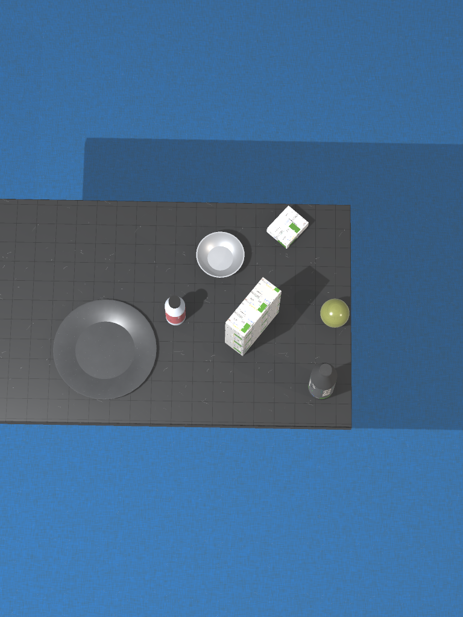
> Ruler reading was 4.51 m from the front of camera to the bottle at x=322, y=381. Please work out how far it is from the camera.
4.51 m
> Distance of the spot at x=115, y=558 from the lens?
5.61 m
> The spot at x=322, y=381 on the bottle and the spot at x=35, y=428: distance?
1.57 m
